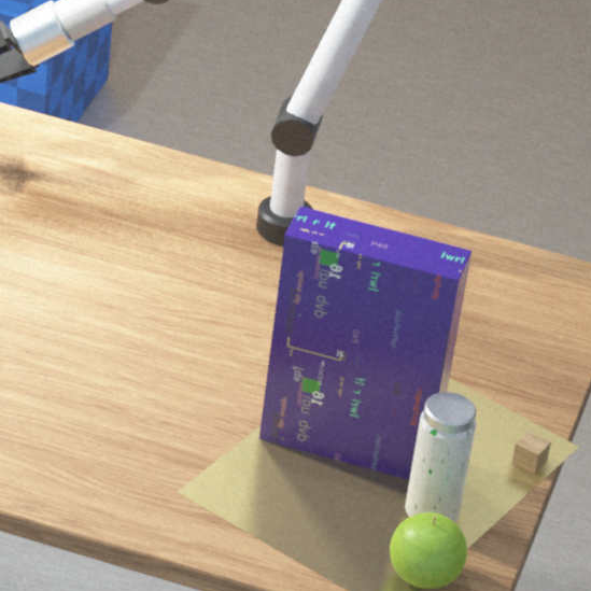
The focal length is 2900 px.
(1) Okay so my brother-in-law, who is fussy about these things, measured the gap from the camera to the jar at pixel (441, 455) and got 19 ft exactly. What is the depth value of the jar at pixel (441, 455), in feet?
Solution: 19
